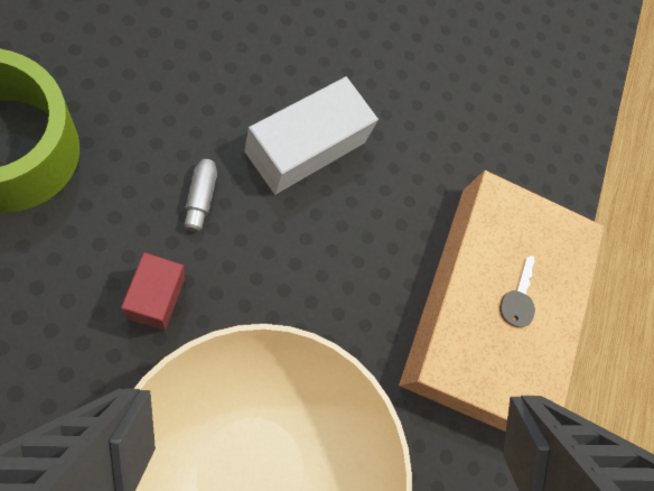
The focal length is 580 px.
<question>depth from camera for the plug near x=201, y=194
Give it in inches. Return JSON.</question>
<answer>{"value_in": 16.1}</answer>
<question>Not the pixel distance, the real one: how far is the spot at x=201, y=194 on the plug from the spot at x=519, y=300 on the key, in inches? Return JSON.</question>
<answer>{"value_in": 9.3}</answer>
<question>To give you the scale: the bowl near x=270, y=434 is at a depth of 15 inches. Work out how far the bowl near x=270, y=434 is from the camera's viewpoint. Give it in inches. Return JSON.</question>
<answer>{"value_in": 15}</answer>
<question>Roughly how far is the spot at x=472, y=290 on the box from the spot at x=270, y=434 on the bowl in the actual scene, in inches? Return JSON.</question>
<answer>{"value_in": 6.6}</answer>
